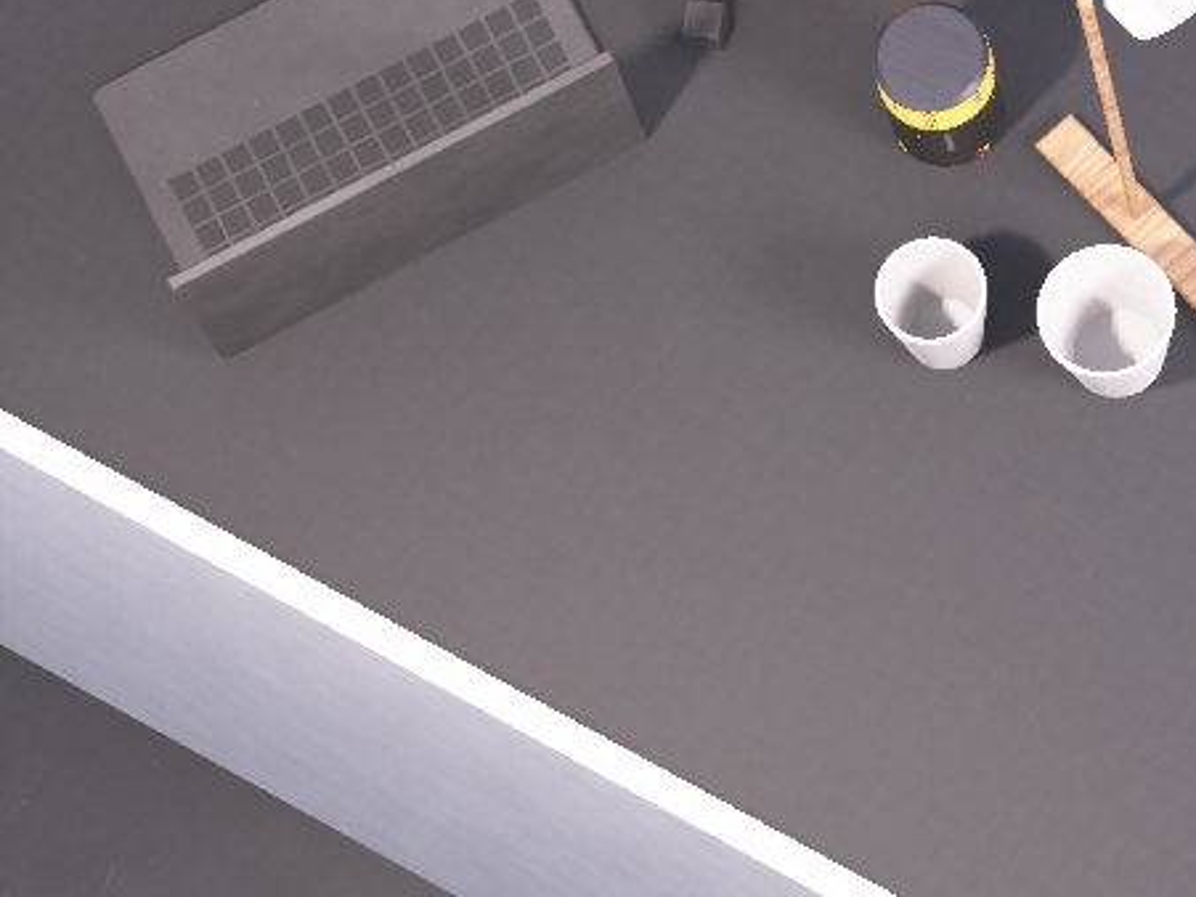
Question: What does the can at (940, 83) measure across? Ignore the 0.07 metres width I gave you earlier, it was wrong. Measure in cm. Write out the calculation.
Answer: Depth ≈ 420.4 cm
Opposite edges: (884, 102), (992, 66)
Span in the image = sqrt((992 - 884)^2 + (102 - 66)^2) = 114 px
Focal length ≈ 6730 px
True span = depth * span in the image / focal length = 420.4 * 114 / 6730 = 7.1 cm
